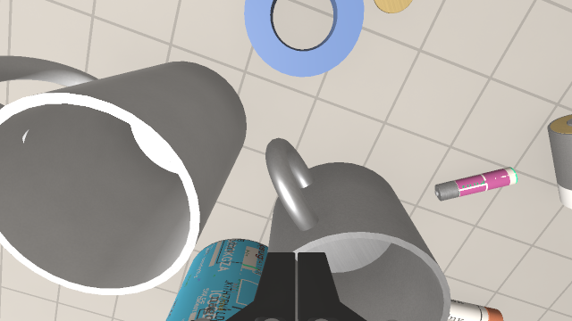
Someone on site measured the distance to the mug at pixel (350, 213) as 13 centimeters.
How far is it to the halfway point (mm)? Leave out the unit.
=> 65
